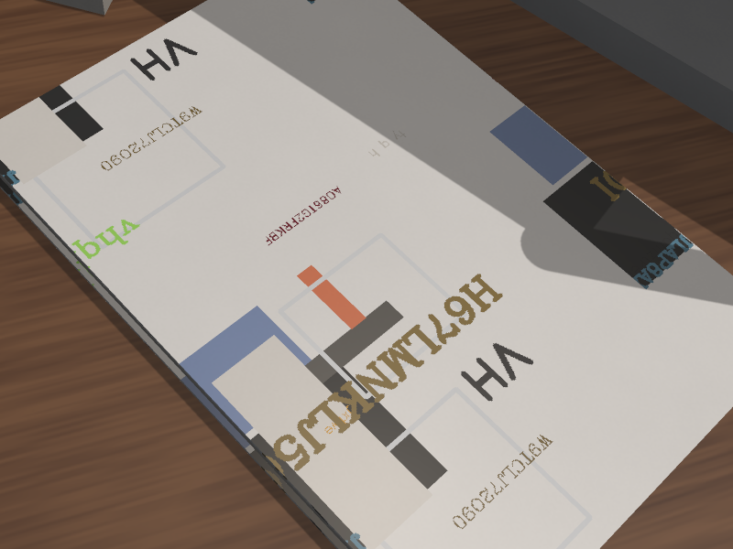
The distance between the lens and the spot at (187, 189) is 264 millimetres.
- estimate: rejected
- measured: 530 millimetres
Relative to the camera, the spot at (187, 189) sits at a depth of 530 millimetres.
